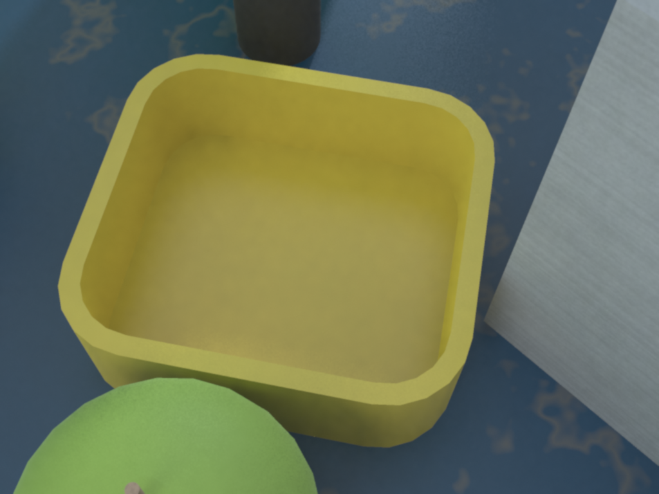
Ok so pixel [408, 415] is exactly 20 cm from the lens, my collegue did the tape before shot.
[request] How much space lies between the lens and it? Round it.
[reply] 20 cm
